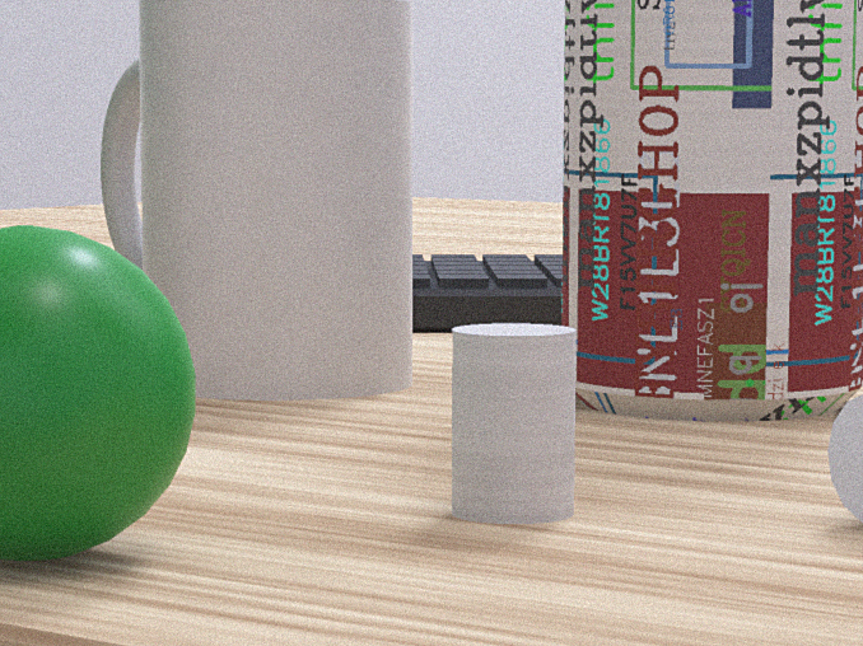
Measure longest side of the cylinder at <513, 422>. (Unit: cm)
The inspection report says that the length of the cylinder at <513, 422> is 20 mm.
The longest visible dimension of the cylinder at <513, 422> is 2 cm.
